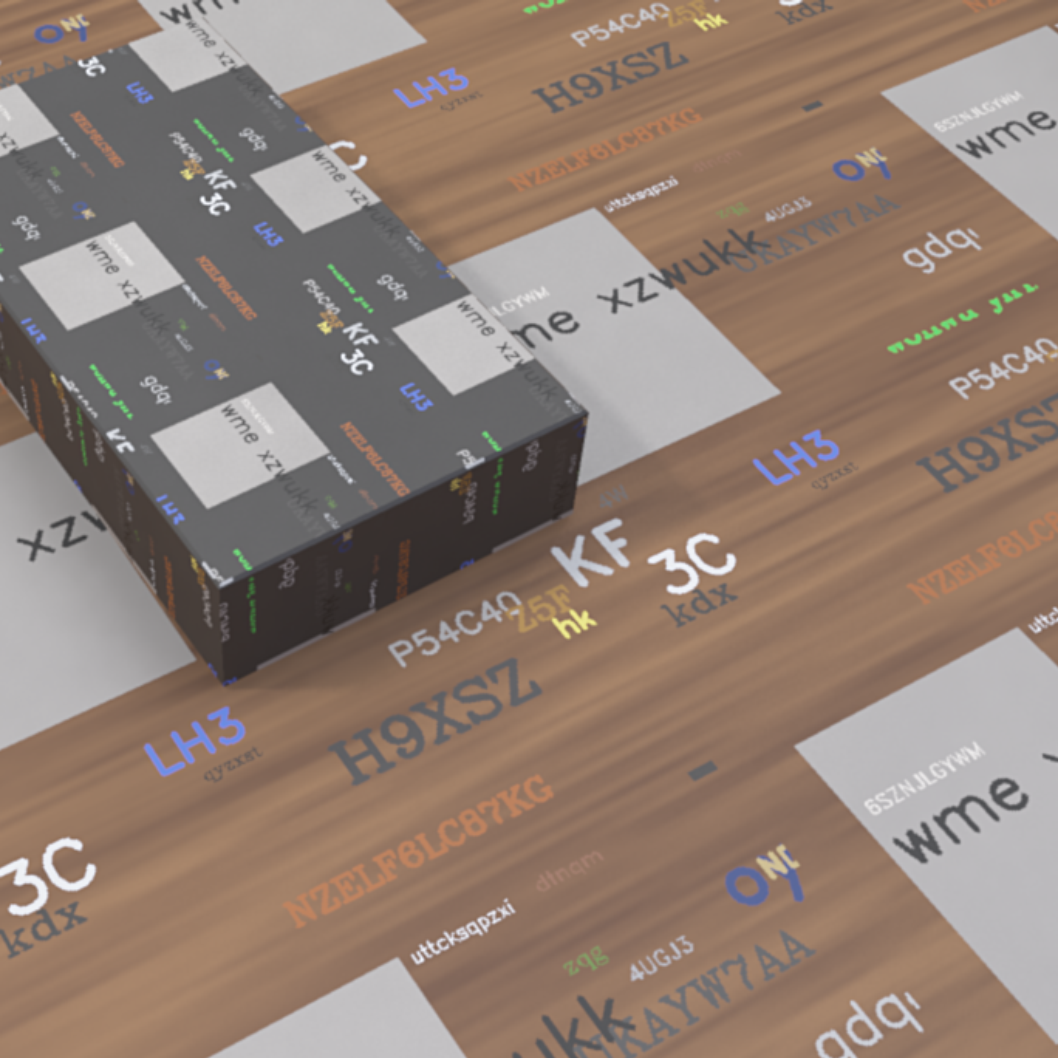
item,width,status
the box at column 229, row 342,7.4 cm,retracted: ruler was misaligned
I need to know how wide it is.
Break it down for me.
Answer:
Distance from the camera ≈ 47.6 cm
Edges: (52, 450), (386, 205)
Span in pixels = √((386 - 52)² + (450 - 205)²) = 414 px
Focal length ≈ 2000 px
Actual span = distance from the camera · span in pixels / focal length = 47.6 · 414 / 2000 = 9.9 cm
